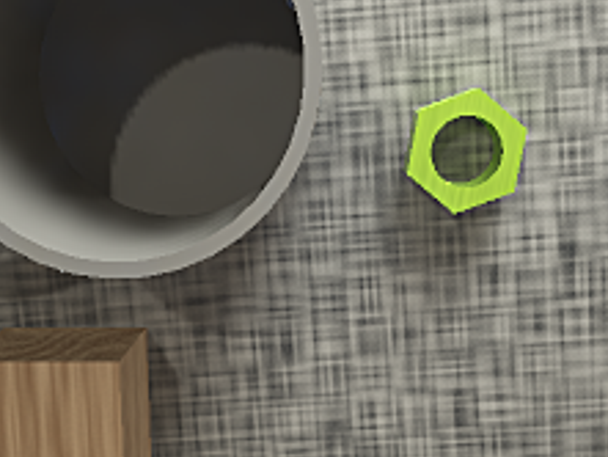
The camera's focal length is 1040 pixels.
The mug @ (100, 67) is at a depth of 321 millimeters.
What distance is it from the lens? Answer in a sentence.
That's 321 millimeters.
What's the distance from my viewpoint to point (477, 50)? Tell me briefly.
324 millimeters.
